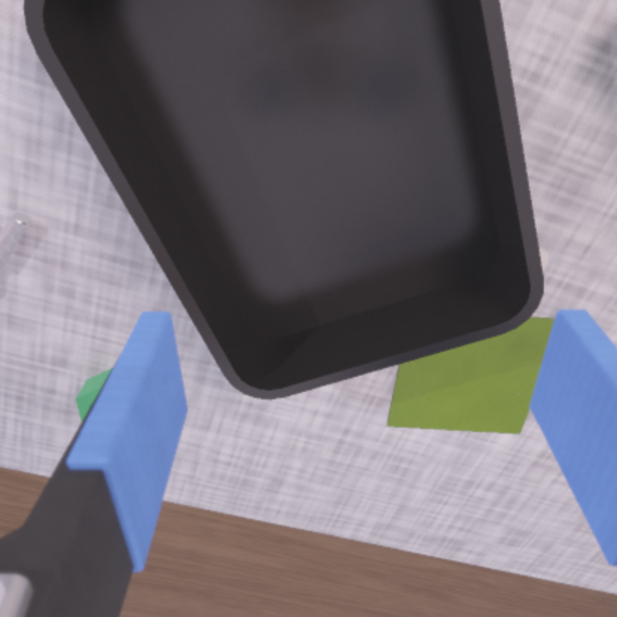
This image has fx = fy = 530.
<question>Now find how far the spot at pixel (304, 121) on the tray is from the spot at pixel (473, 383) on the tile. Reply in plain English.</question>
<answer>Just about 17 cm.</answer>
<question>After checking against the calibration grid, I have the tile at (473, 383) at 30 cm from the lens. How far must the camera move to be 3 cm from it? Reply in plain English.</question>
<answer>Going by the figure you gave, it's 27 cm.</answer>
